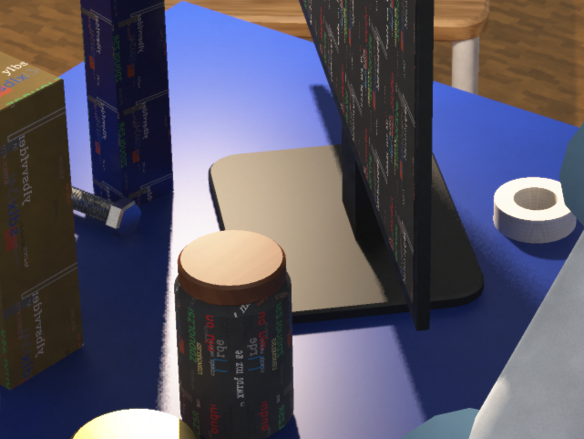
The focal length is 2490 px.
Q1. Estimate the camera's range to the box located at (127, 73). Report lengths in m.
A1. ~1.76 metres

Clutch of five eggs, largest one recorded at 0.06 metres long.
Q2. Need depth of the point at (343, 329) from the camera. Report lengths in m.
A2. ~1.69 metres

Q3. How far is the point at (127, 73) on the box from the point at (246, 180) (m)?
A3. ~0.13 metres

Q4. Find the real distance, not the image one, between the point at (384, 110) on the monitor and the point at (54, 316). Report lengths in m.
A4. ~0.27 metres

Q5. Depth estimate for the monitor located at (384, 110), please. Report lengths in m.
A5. ~1.53 metres

